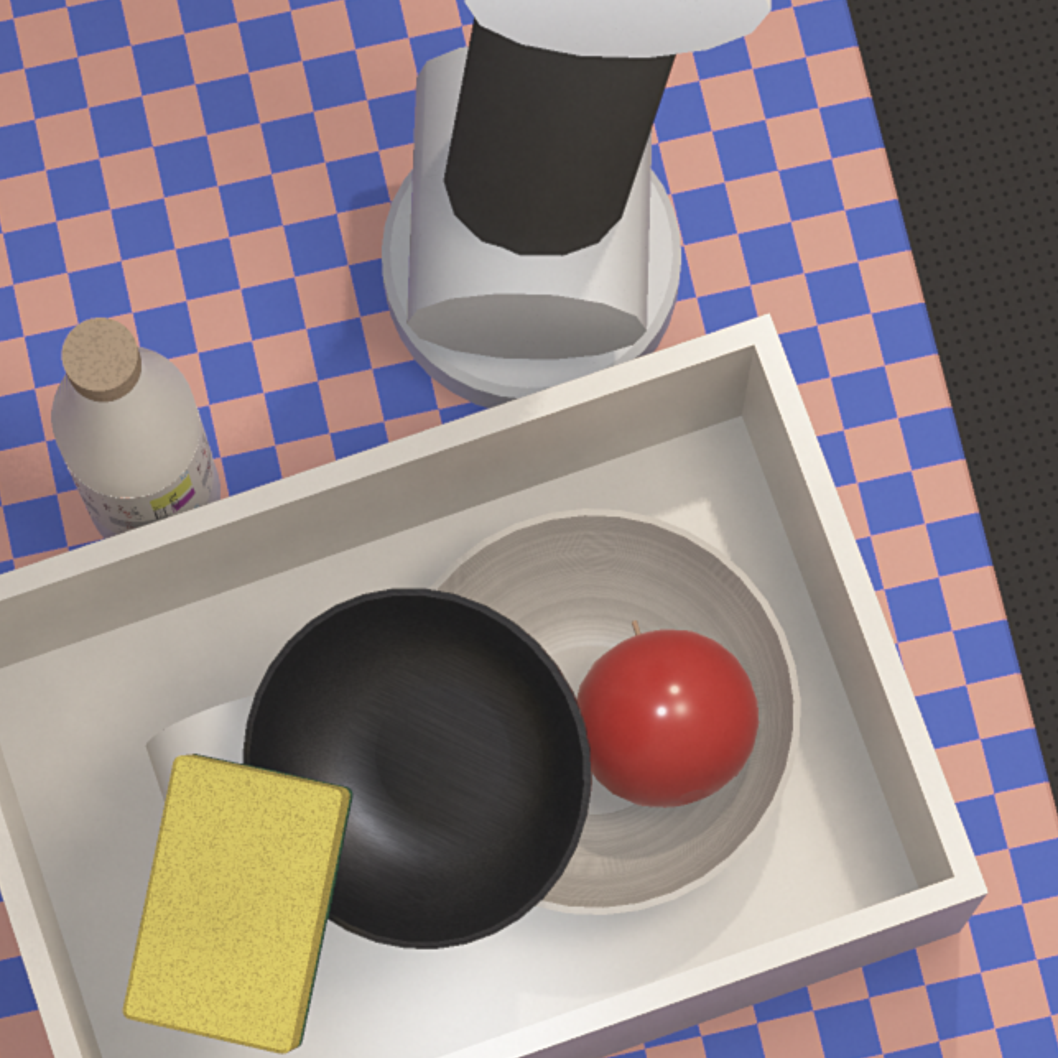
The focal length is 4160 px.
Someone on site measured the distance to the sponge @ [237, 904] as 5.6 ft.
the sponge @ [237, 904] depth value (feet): 5.6
